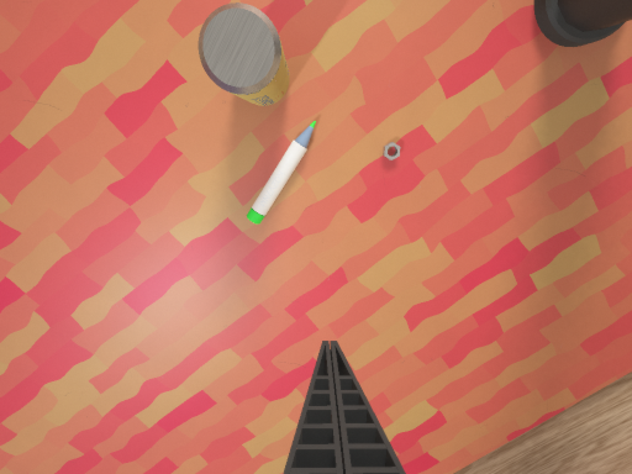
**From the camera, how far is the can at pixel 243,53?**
About 22.3 cm from the camera.

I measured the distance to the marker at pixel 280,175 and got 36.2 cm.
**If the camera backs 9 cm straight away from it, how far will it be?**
That comes to 45.2 cm.

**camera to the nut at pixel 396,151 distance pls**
The camera is 36.9 cm from the nut at pixel 396,151.

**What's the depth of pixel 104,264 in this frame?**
40.3 cm from the camera.

